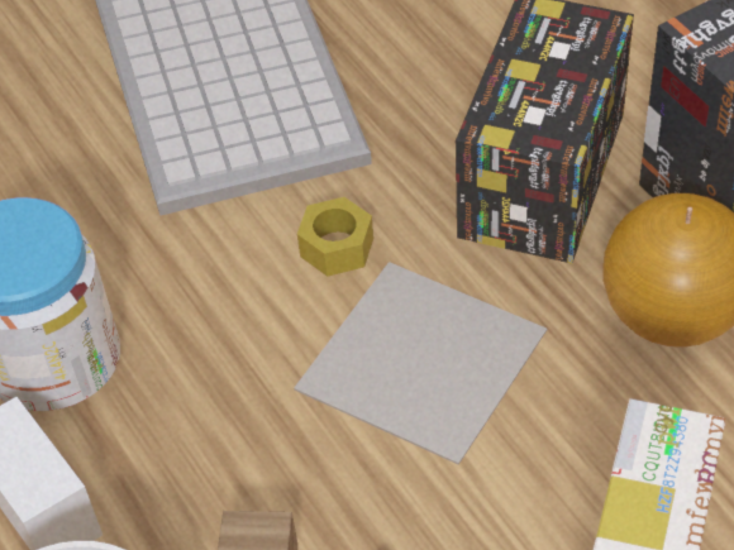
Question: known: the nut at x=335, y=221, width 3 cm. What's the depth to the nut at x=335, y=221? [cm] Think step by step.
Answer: Real size = 3.0 cm (from the question)
Opposite edges: (299, 245), (372, 227)
Apparent size = √((372 − 299)² + (245 − 227)²) = 75 px
Focal length ≈ 1590 px
Depth = focal length × real size ÷ apparent size = 1590 × 3.0 ÷ 75 = 63.6 cm
